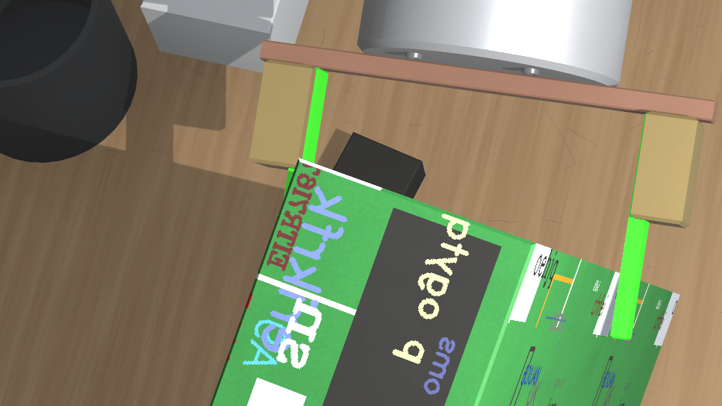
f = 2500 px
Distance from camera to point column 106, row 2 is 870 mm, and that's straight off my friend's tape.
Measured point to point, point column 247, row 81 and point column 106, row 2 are 68 mm apart.
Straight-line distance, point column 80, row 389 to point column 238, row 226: 81 mm.
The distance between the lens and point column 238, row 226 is 890 mm.
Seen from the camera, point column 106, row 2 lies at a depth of 870 mm.
